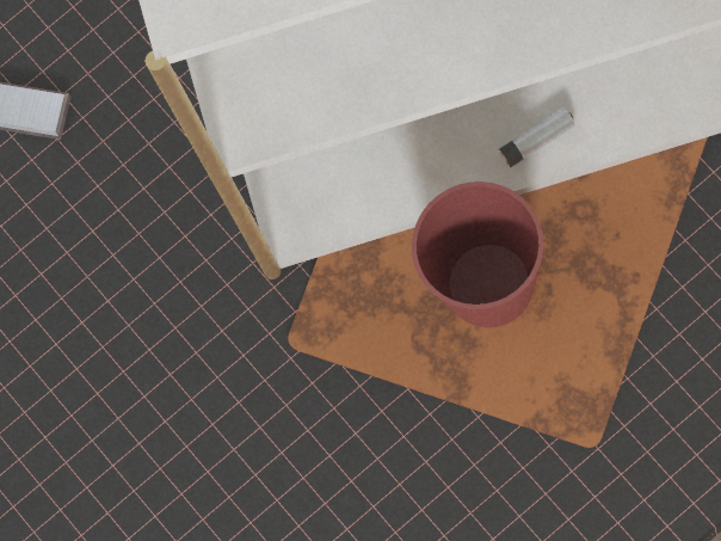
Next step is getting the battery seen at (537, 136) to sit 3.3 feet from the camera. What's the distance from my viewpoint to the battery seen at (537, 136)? approx. 6.5 feet
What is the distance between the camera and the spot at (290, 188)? approx. 6.6 feet
